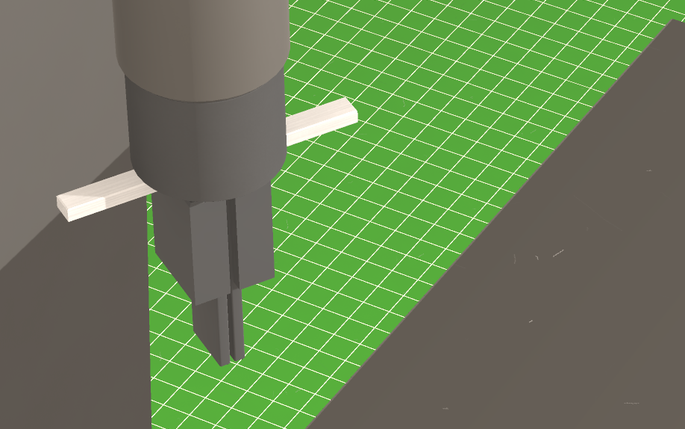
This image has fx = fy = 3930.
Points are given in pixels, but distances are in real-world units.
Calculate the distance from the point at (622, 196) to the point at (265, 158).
about 49cm
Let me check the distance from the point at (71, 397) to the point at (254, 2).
about 93cm
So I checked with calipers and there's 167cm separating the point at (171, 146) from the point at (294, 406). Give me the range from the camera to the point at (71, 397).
about 225cm
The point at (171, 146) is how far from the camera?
about 138cm
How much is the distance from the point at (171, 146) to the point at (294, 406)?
167cm
